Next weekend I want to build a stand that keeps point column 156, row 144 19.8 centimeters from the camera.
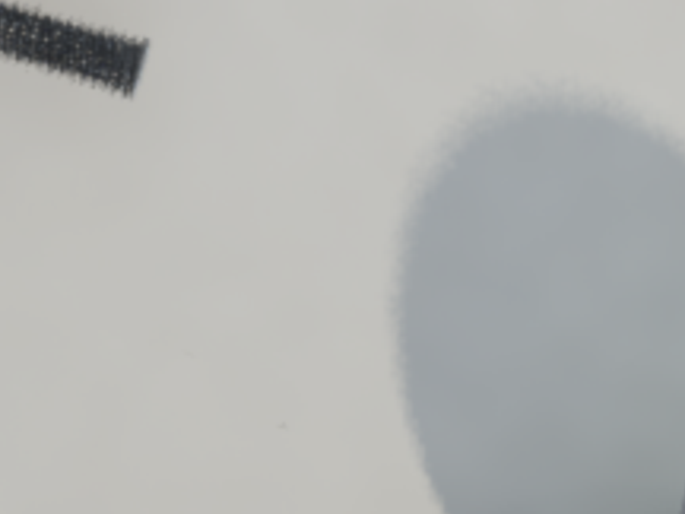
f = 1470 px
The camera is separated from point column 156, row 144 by 18.8 centimeters.
